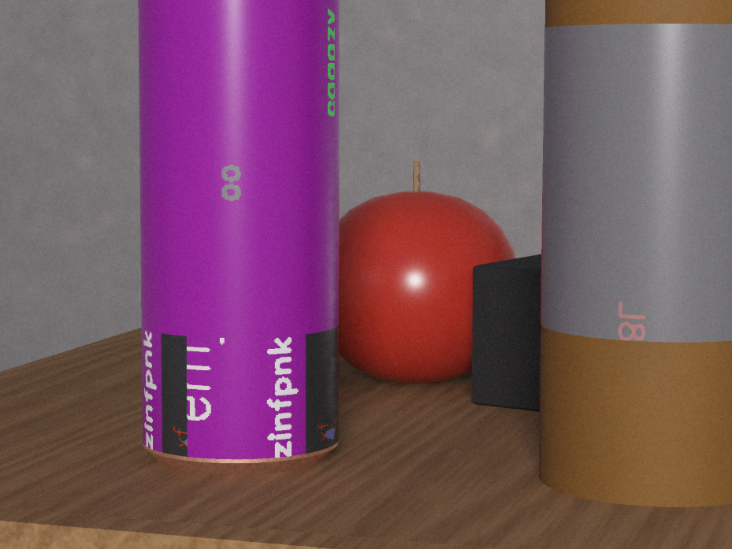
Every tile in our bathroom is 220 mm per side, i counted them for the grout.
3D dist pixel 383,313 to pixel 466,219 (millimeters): 43
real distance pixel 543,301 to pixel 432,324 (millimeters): 123
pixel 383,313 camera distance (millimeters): 562
